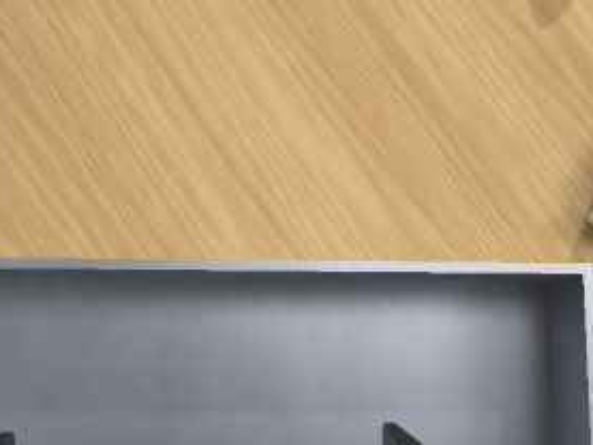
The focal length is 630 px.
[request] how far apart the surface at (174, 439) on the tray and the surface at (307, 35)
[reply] 14.7 cm
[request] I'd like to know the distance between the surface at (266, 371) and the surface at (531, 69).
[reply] 14.3 cm
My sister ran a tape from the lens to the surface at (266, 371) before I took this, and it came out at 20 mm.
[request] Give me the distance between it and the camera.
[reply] About 20.4 cm, going by the photo. Is 20 mm a typo?
